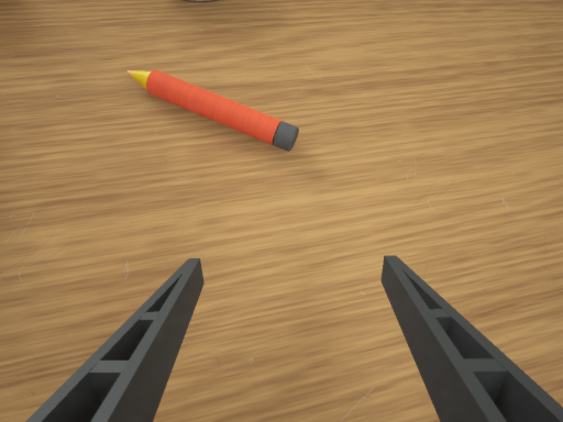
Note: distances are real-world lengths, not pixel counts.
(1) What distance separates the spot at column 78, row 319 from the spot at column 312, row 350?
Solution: 4.6 inches.
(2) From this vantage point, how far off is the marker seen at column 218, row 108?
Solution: 7.2 inches.
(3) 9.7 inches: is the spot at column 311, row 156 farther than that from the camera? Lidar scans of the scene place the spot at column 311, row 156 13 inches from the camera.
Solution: Yes.
